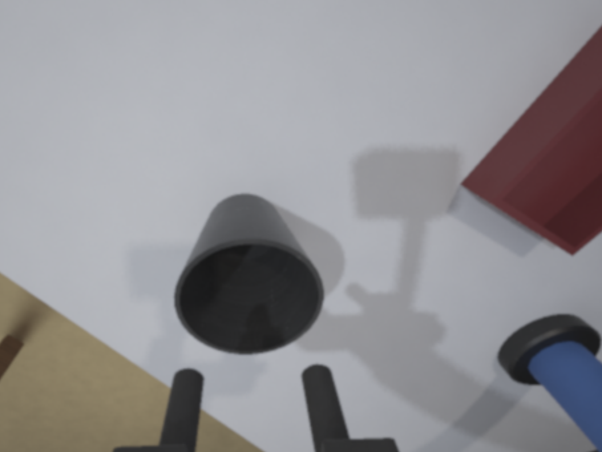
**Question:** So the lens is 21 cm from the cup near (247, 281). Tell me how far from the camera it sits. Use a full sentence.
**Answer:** Relative to the camera, the cup near (247, 281) sits at a depth of 21 cm.

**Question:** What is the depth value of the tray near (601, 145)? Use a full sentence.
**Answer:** Seen from the camera, the tray near (601, 145) lies at a depth of 23.7 cm.

